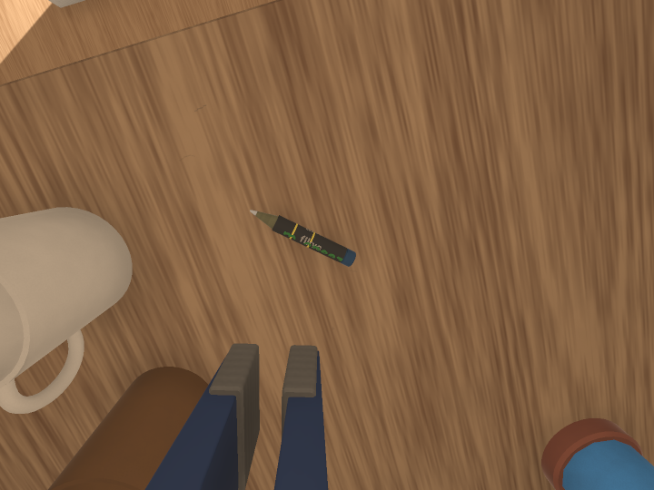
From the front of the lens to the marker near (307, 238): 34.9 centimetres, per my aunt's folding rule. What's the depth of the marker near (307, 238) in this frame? The camera sees the marker near (307, 238) at a depth of 34.9 centimetres.
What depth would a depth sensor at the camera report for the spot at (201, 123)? The camera is separated from the spot at (201, 123) by 33.3 centimetres.
